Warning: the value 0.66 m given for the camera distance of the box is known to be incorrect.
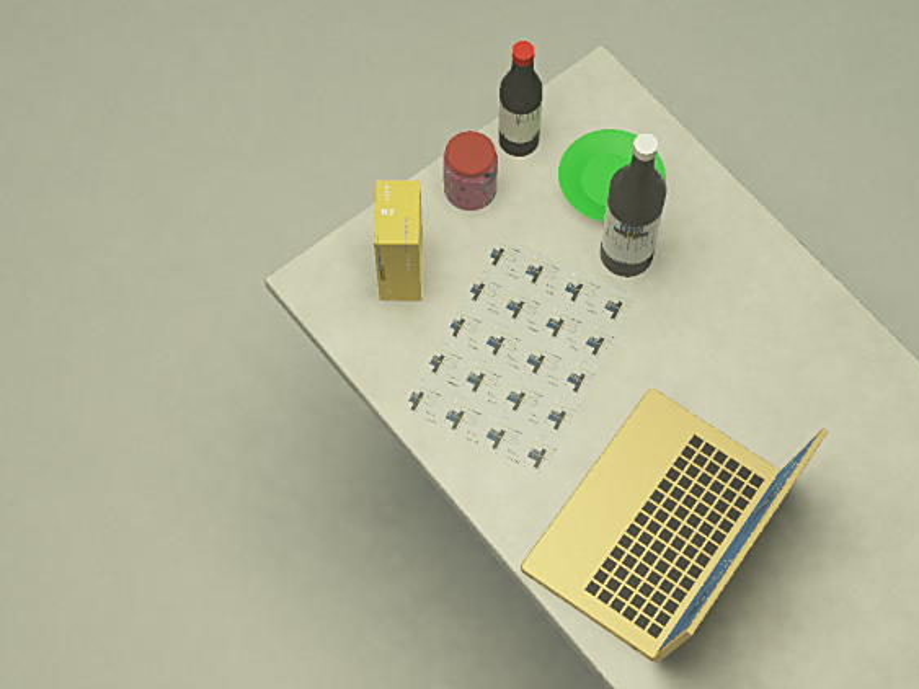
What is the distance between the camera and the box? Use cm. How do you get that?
Actual size ≈ 6.2 cm
Opposite edges: (374, 240), (421, 240)
Size in pixels = 421 − 374 = 47 px
Focal length ≈ 1750 px
Distance from the camera = focal length × actual size ÷ size in pixels = 1750 × 6.2 ÷ 47 = 230.9 cm
